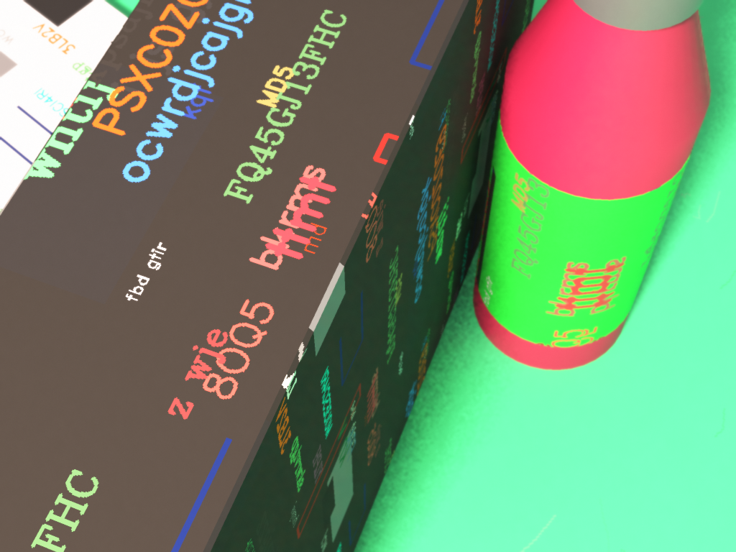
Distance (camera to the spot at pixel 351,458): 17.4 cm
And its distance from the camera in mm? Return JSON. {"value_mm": 174}
